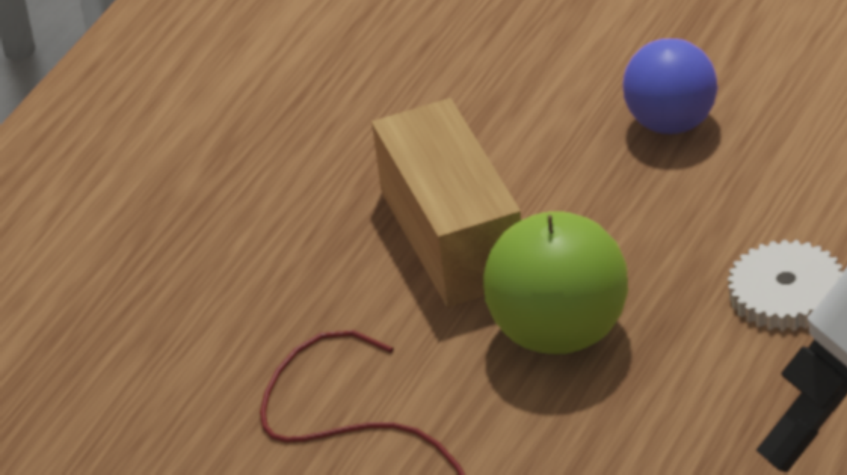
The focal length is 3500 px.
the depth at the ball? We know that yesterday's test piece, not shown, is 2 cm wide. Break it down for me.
Physical size ≈ 4.9 cm
Endpoints: (622, 86), (716, 86)
Apparent size = 716 - 622 = 94 px
Distance from the camera = focal length × physical size / apparent size = 3500 × 4.9 / 94 = 182.4 cm
